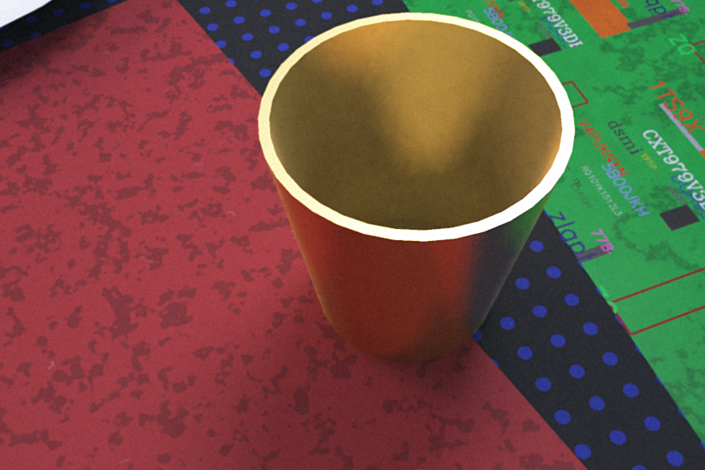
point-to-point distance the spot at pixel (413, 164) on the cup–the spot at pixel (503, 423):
94 millimeters.
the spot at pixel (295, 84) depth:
265 millimeters.
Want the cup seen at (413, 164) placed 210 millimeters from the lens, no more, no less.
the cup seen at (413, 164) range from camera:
312 millimeters.
